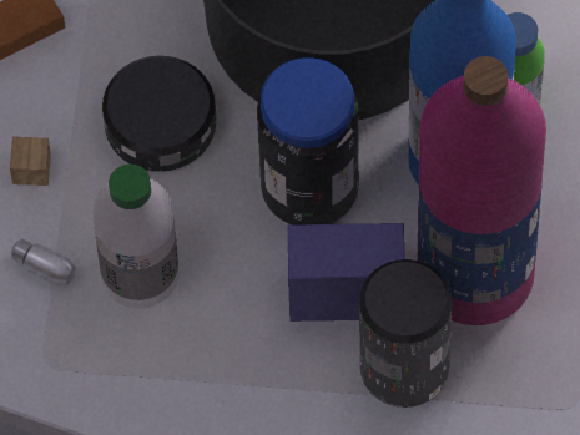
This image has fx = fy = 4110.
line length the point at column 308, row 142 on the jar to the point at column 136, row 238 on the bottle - 0.5 ft
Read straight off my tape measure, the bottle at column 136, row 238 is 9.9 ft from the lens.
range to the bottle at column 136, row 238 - 9.9 ft
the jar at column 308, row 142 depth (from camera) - 9.9 ft
